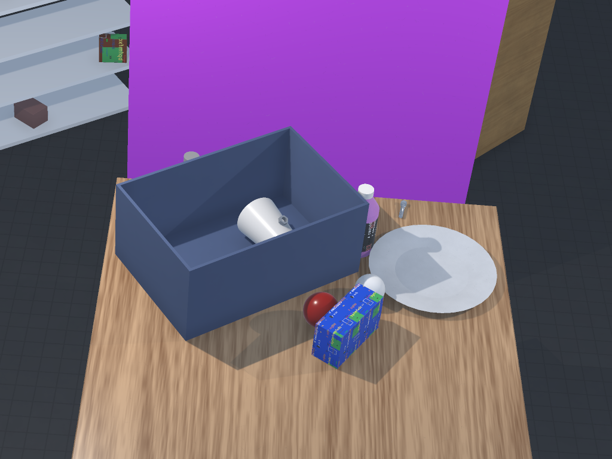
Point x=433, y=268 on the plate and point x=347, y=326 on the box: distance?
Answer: 0.31 metres
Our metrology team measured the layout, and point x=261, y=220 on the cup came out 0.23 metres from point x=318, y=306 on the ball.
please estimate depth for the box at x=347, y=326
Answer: 2.55 metres
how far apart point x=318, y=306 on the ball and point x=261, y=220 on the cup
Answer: 0.23 metres
